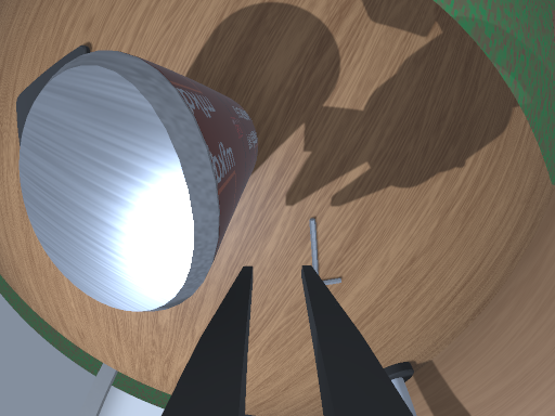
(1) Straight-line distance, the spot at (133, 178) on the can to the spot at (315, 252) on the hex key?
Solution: 149 mm
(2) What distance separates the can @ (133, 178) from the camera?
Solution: 35 mm
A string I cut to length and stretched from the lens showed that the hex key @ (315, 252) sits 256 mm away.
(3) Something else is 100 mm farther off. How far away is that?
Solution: 356 mm
